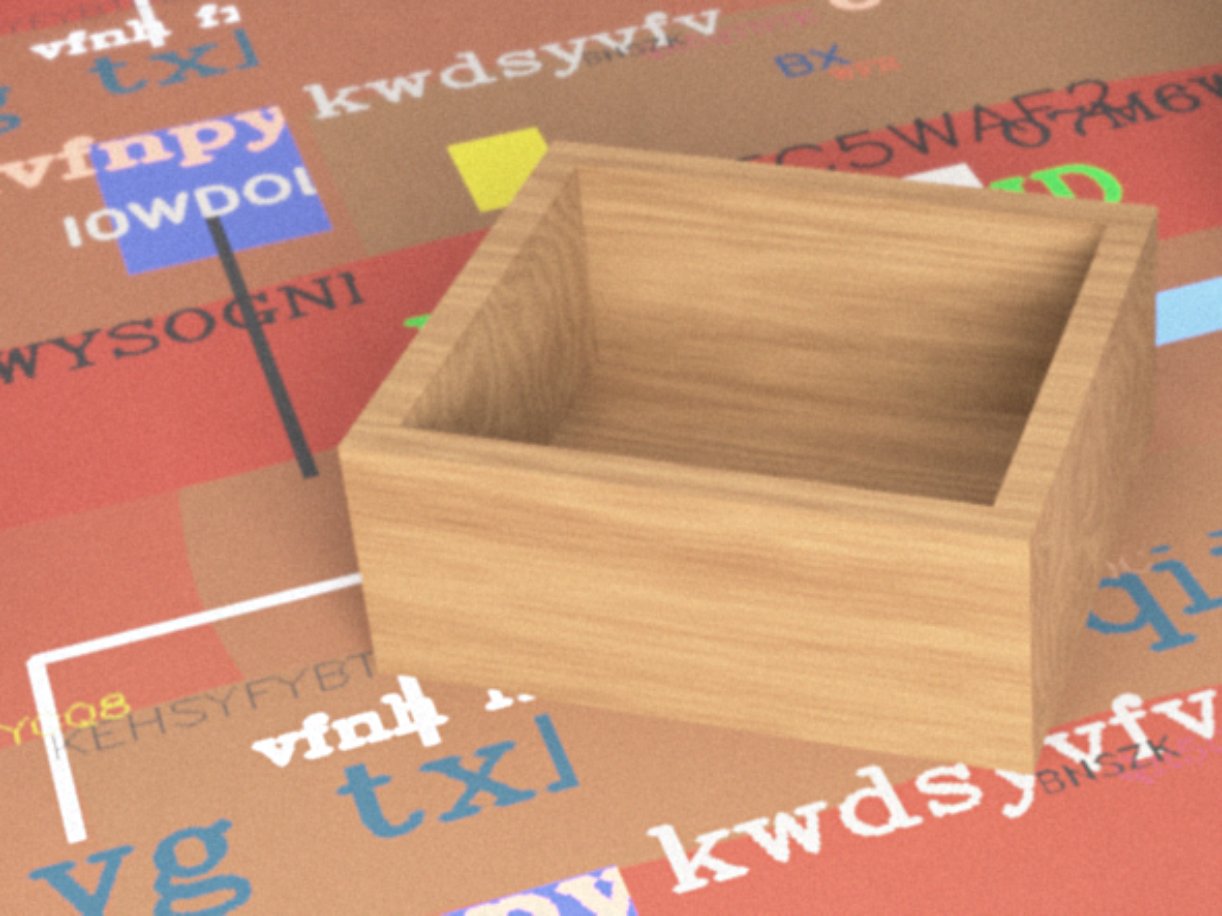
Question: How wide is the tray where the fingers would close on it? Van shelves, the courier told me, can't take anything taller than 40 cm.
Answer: 10.6 cm

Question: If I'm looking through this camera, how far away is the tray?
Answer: 47.1 cm

